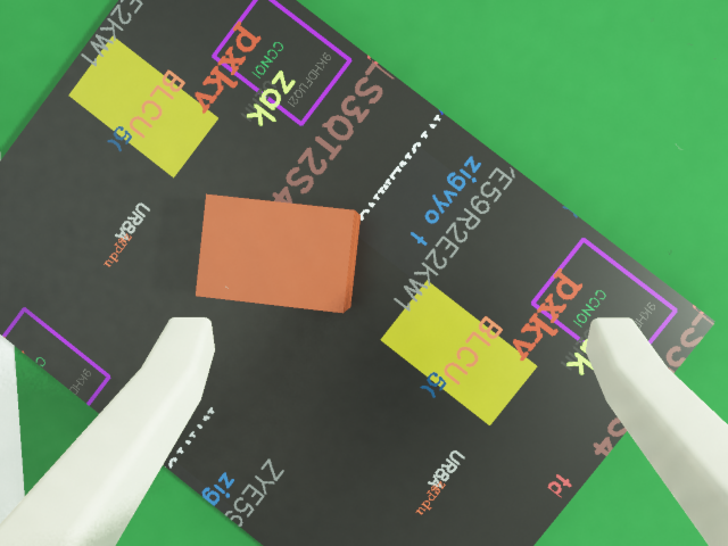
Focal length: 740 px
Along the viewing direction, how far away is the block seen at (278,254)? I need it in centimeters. around 23.6 cm
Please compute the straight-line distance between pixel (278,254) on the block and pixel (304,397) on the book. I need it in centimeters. around 5.9 cm
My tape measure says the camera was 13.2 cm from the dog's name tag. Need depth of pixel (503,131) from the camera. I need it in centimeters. around 27.3 cm
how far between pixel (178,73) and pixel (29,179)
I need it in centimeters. around 6.7 cm
